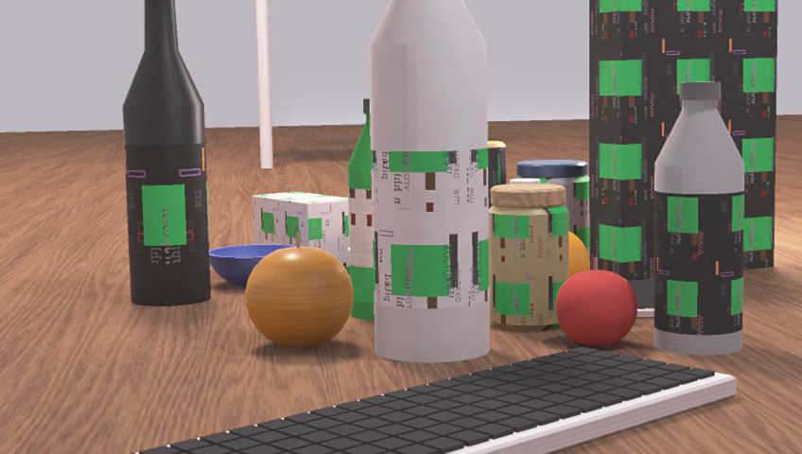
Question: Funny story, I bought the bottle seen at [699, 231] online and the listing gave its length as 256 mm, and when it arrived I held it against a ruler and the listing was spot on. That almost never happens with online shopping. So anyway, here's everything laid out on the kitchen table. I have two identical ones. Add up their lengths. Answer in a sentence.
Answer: Going by the figure you gave, it's 512 mm.

